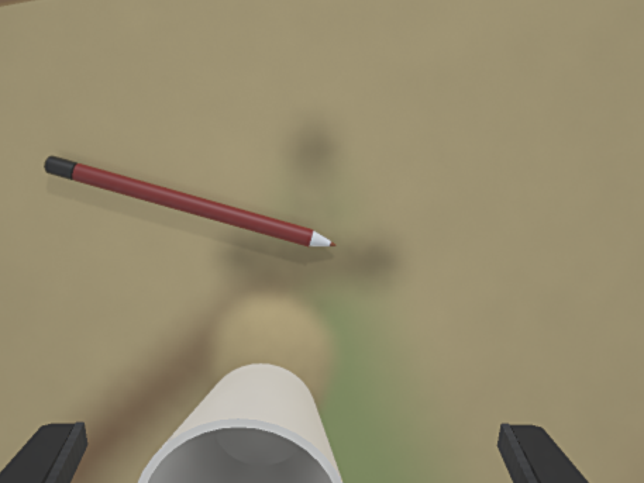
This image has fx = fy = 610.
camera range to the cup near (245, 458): 28cm
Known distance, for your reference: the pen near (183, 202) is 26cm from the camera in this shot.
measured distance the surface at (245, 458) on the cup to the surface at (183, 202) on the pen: 12cm
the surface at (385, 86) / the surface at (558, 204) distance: 9cm
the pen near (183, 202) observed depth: 26cm
